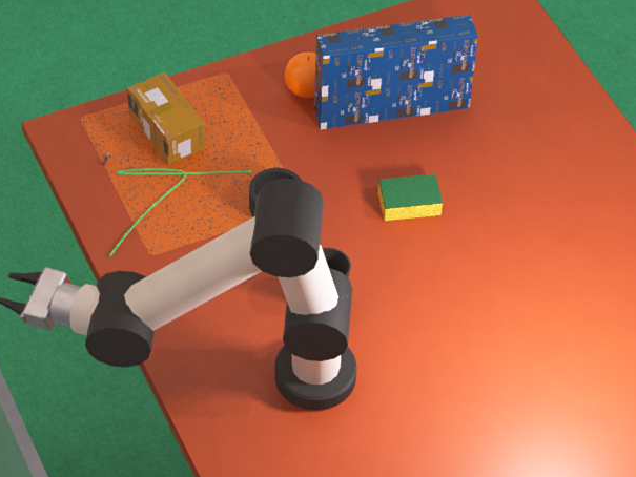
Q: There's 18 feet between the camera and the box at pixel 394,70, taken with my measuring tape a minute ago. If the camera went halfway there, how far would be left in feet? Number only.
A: 9
